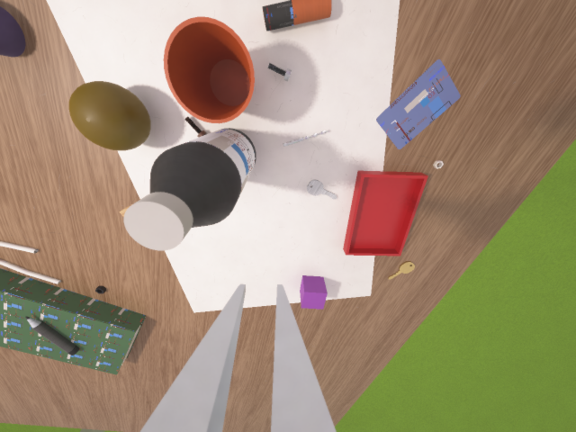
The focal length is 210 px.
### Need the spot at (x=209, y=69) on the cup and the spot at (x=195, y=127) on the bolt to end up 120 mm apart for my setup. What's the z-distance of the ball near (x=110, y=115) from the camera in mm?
199 mm

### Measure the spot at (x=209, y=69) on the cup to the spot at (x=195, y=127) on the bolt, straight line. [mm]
63 mm

